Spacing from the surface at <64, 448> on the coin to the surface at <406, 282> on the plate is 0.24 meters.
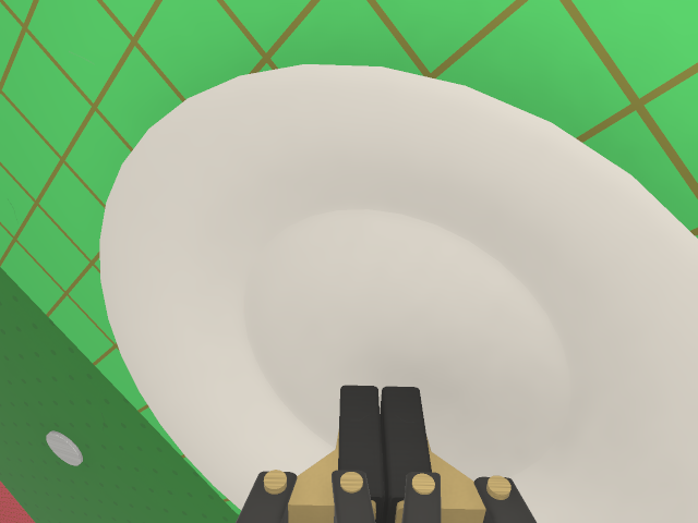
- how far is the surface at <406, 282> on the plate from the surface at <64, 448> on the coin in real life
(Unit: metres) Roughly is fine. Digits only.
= 0.24
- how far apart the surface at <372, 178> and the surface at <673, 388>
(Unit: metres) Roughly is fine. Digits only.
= 0.07
